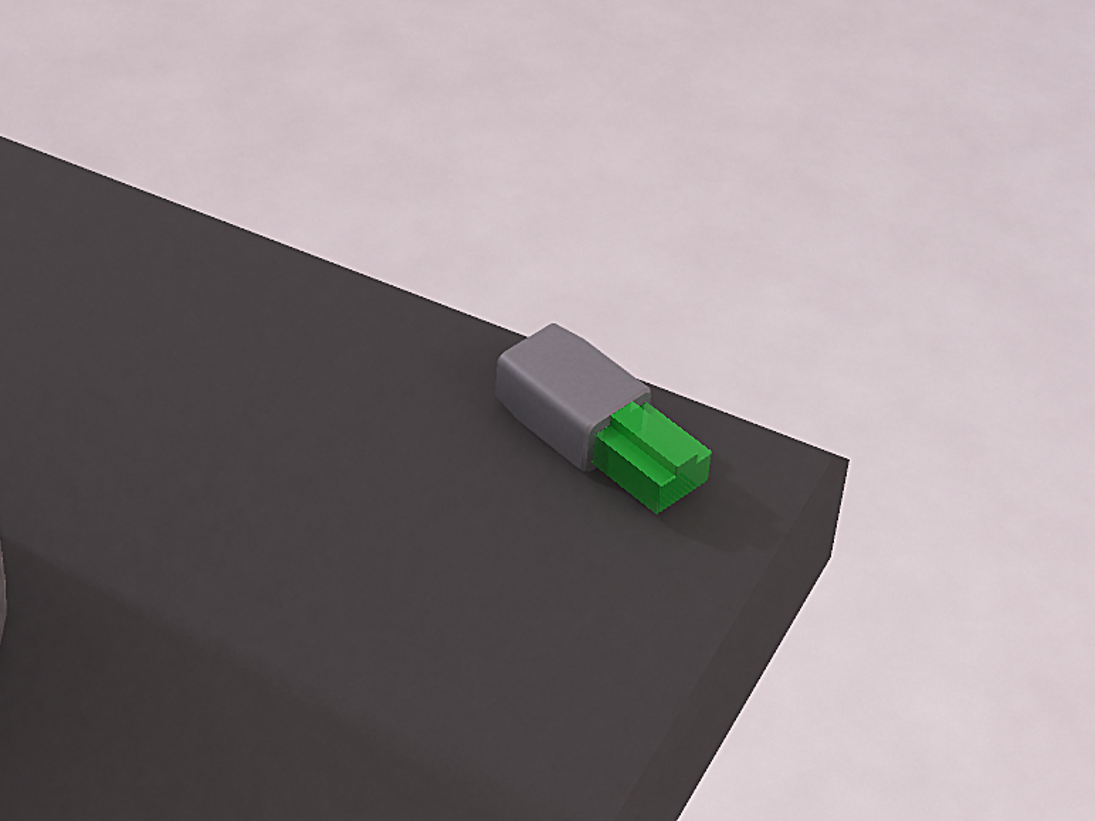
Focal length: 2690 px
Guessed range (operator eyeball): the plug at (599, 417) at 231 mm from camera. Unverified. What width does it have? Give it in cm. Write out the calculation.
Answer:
Distance from the camera ≈ 43.3 cm
Opposite edges: (569, 461), (635, 378)
Span in pixels = sqrt((635 - 569)^2 + (461 - 378)^2) = 106 px
Actual span = distance from the camera * span in pixels / focal length = 43.3 * 106 / 2690 = 1.7 cm
